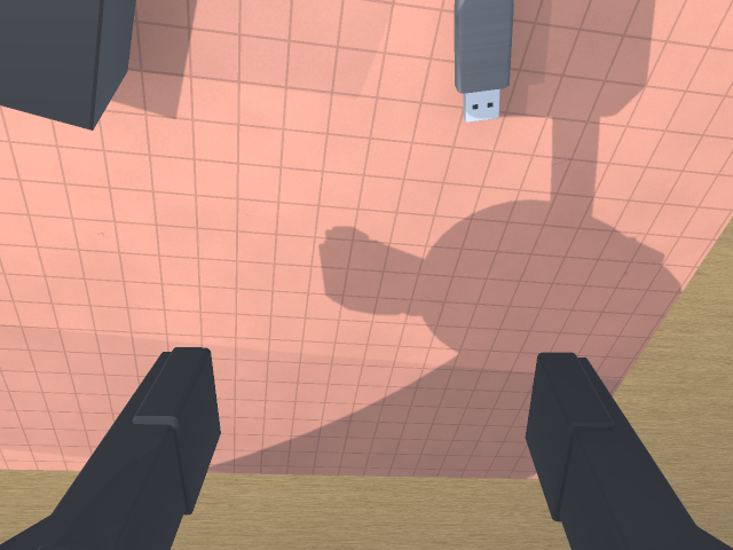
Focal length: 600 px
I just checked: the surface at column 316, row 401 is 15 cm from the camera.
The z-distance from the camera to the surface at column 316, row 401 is 15 cm.
